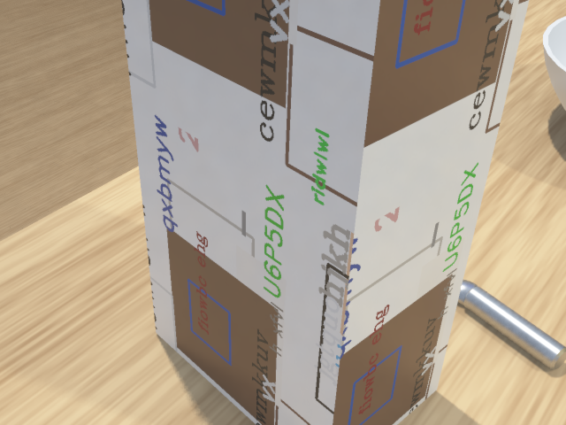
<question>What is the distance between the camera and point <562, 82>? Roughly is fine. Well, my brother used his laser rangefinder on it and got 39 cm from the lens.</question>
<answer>39 cm</answer>
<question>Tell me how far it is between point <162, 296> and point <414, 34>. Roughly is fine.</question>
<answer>approx. 16 cm</answer>
